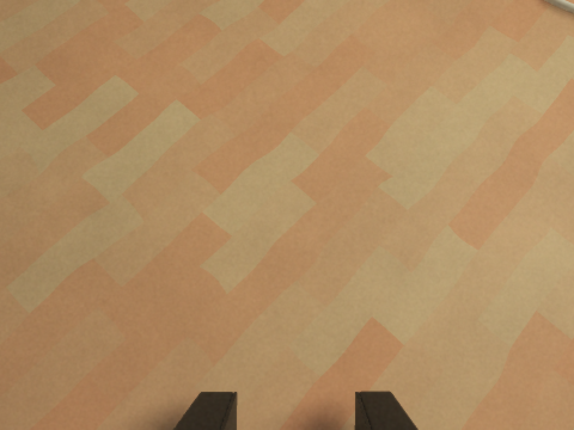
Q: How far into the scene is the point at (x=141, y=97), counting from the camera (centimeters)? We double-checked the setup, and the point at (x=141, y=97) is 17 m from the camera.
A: About 17.4 cm, going by the photo. Is 17 m a typo?
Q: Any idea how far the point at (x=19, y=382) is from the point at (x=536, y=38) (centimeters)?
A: 23.7 cm
